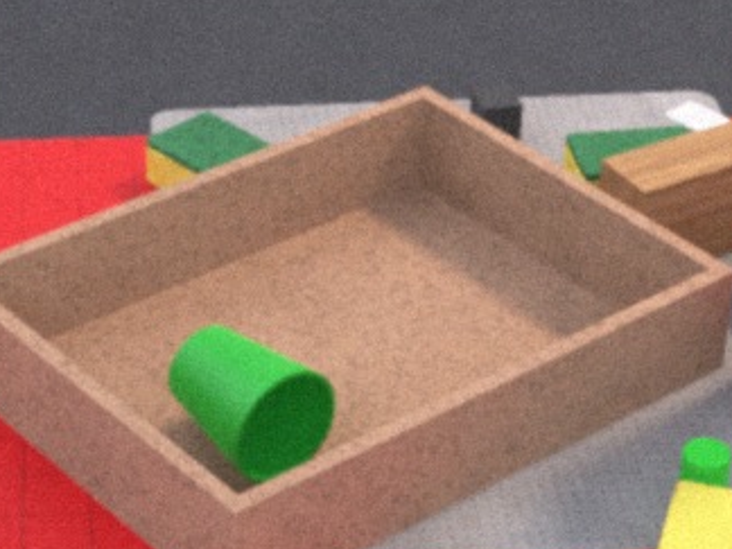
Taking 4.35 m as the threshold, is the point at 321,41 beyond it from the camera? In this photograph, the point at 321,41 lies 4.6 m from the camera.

Yes

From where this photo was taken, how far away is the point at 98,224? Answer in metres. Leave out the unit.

1.94

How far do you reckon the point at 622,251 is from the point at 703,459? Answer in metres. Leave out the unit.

0.25

